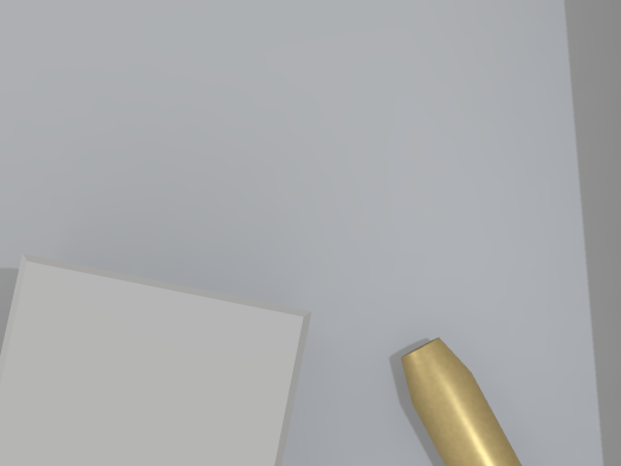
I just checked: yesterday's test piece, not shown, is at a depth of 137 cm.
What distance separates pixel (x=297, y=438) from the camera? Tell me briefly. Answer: 26.5 cm, roughly.
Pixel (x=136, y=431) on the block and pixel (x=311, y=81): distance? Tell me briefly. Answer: Approximately 7.2 cm.
